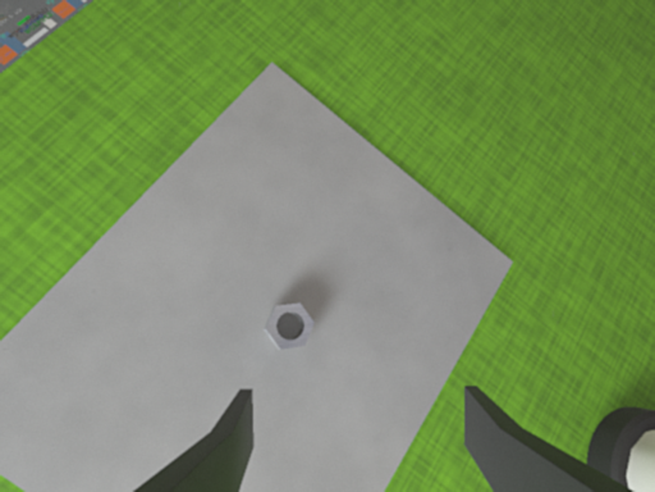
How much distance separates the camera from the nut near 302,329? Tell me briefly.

Depth: 25.7 centimetres.

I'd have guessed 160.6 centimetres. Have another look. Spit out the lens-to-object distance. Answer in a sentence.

It's 25.7 centimetres away.

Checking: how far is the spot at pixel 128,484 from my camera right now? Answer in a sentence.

The depth is 22.7 centimetres.

